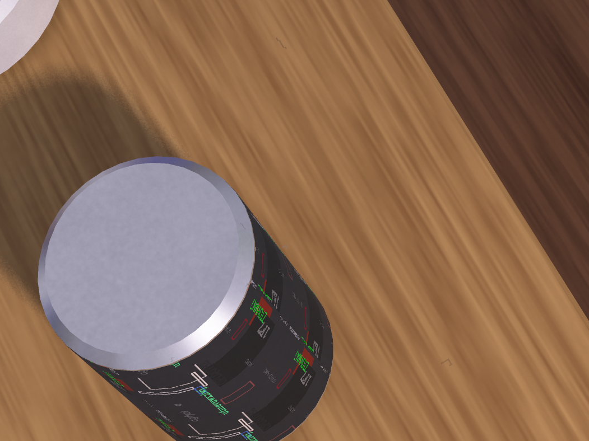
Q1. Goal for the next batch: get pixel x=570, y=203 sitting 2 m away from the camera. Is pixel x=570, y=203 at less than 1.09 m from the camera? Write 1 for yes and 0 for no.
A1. 0

